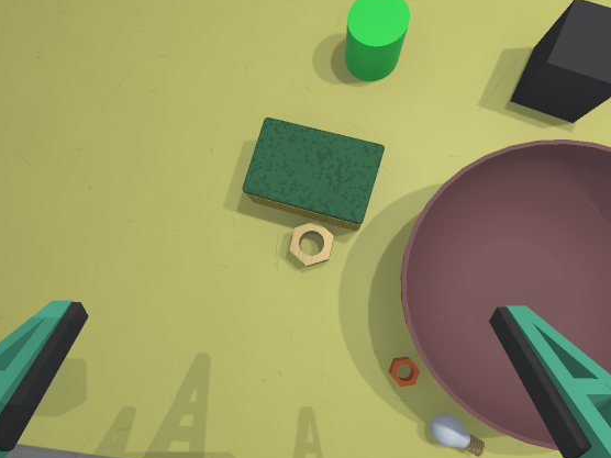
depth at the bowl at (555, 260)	28.1 cm.
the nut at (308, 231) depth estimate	28.5 cm.
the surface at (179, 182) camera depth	31.8 cm.
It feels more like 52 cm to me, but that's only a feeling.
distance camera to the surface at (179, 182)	31.8 cm.
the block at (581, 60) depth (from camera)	25.7 cm.
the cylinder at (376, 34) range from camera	27.7 cm.
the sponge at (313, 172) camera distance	27.1 cm.
